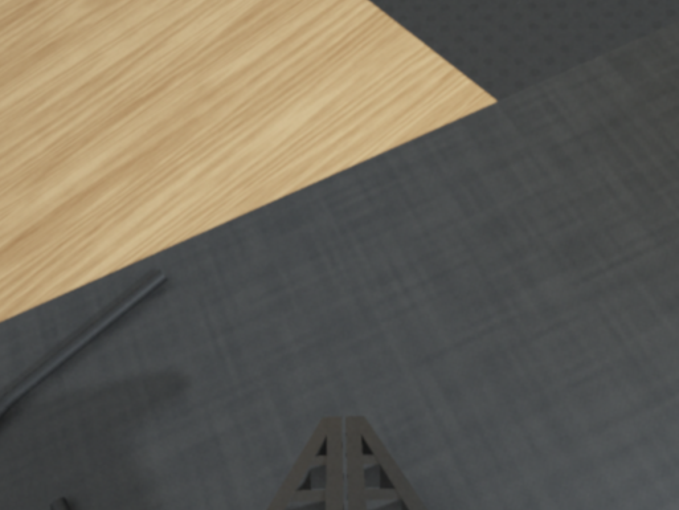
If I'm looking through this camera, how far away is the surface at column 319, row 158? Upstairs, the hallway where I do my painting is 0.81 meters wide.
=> 0.241 meters
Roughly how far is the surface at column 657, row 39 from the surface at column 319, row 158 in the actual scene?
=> 0.137 meters
